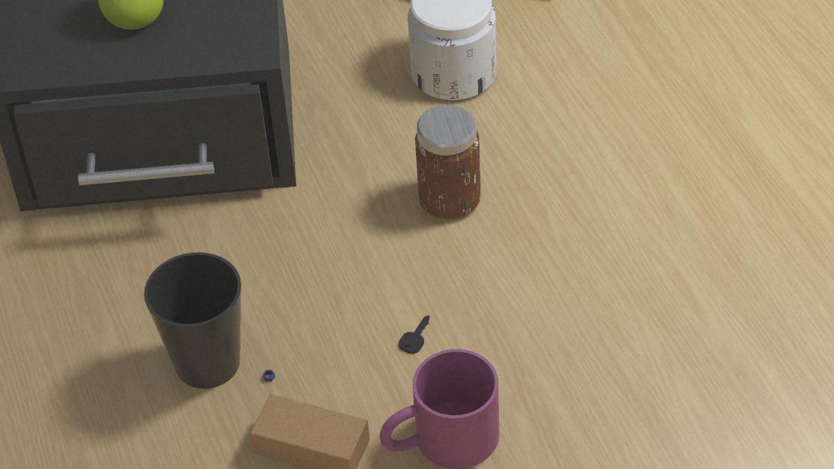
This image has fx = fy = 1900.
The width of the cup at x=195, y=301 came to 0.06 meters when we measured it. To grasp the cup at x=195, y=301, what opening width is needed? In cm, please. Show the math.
Physical size = 6.0 cm (from the question)
Answer: 6.0 cm
